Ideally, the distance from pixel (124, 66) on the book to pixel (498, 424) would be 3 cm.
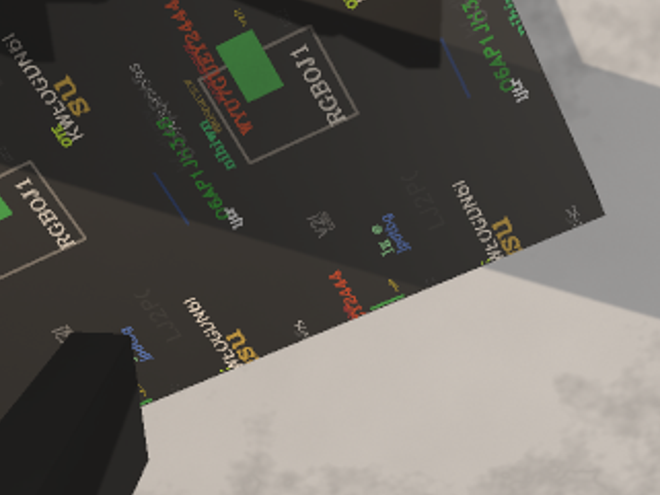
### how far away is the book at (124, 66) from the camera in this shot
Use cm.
19

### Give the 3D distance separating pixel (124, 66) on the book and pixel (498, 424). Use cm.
13

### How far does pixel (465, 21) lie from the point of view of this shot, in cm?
17

